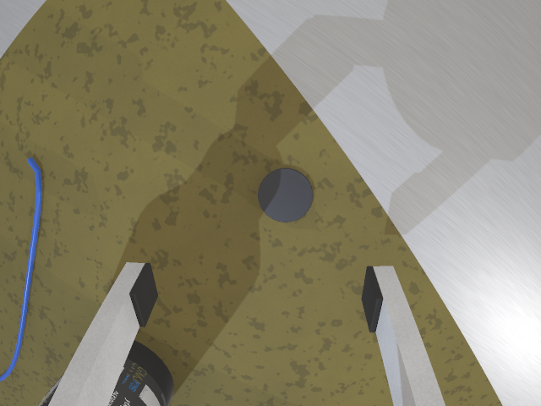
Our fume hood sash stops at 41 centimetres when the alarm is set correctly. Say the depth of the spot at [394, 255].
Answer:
15 centimetres
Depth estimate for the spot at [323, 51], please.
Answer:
13.3 centimetres
